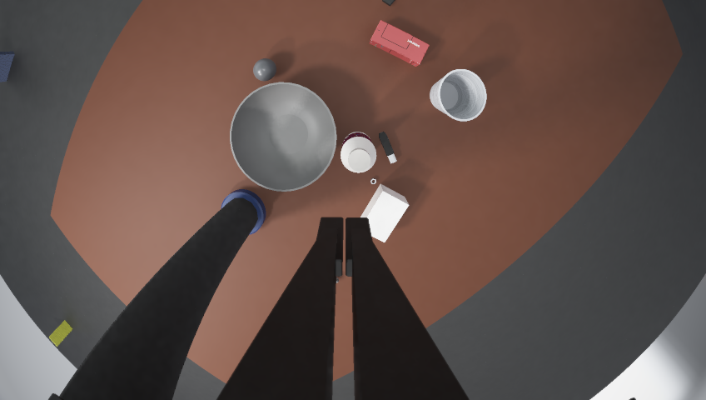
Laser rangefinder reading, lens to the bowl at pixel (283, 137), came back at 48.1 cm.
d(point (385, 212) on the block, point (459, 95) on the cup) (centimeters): 24.6
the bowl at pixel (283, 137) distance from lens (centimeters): 48.1
